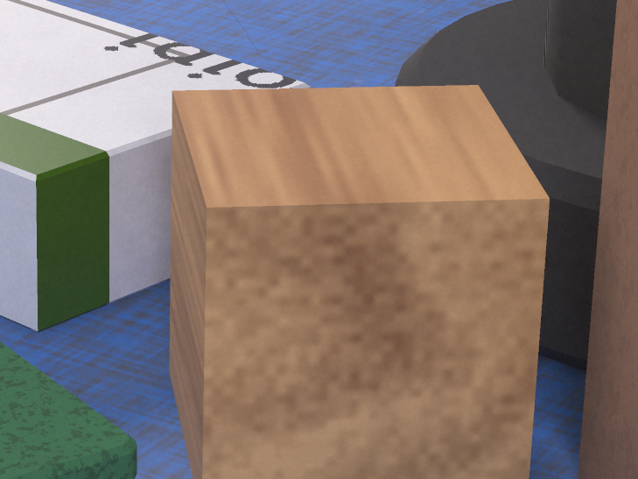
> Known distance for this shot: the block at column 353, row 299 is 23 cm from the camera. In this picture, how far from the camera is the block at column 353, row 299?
That's 23 cm.
